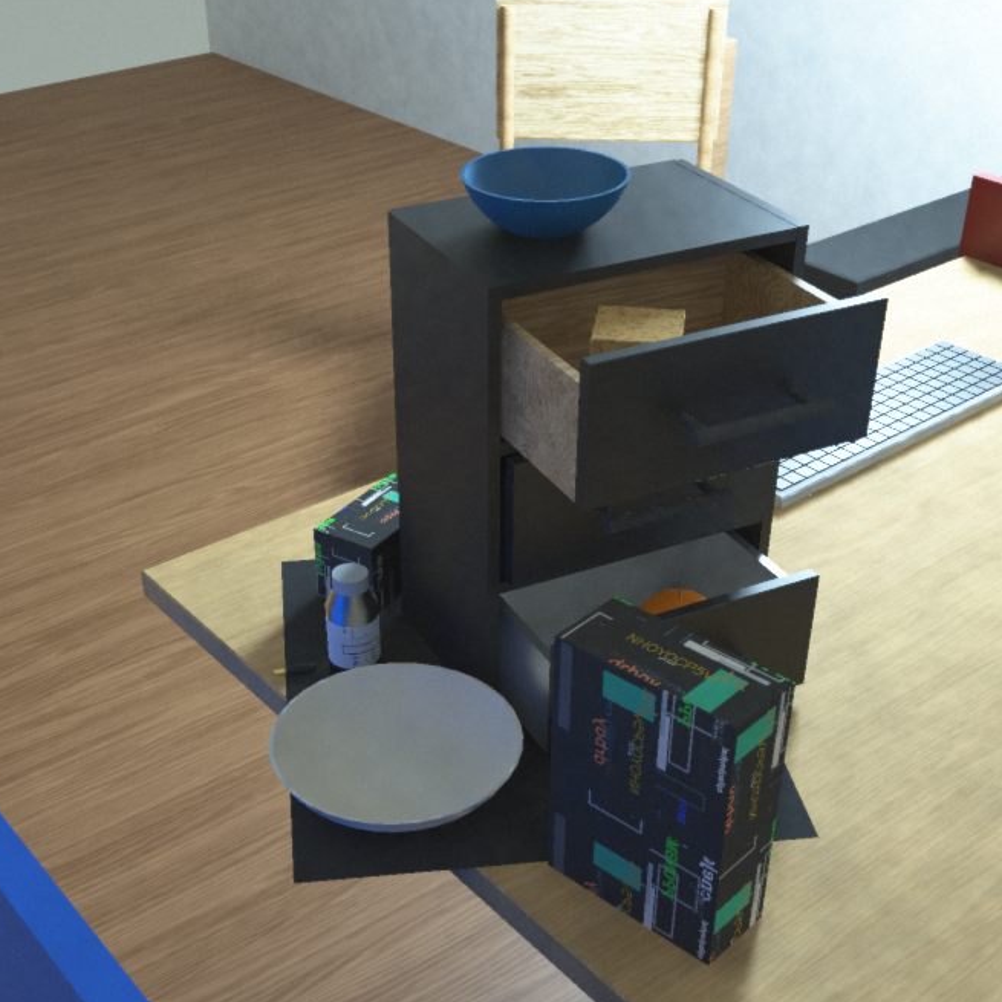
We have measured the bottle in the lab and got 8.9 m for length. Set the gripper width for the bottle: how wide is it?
4.3 cm

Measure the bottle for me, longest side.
About 8.9 cm, going by the photo. Is 8.9 m a typo?

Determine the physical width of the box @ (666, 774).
15.4 cm

